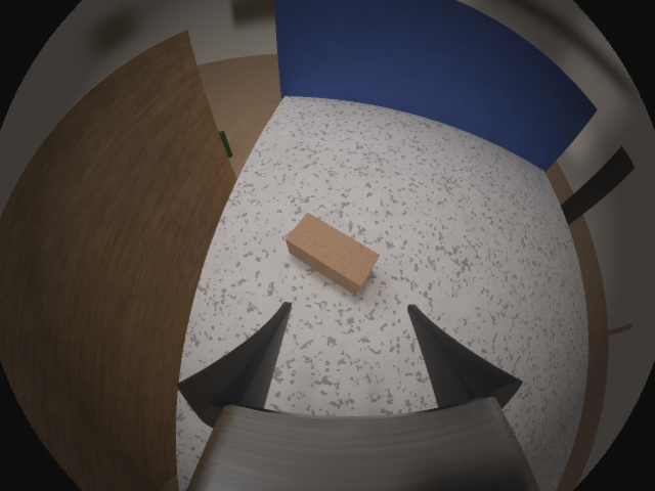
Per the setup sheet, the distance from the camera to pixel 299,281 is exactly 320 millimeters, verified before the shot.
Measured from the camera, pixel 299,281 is 320 millimeters away.
